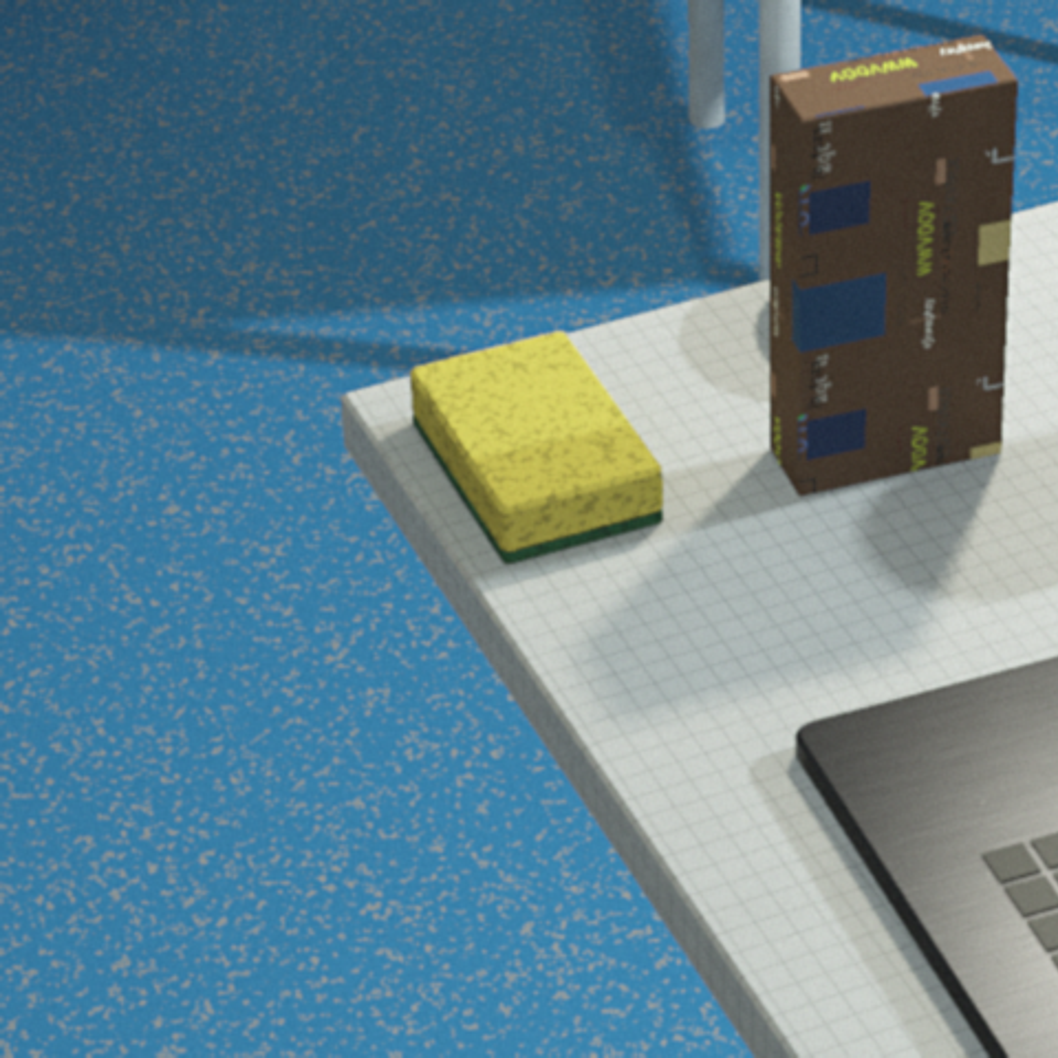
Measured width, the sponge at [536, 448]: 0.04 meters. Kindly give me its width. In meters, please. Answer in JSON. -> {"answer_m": 0.04}
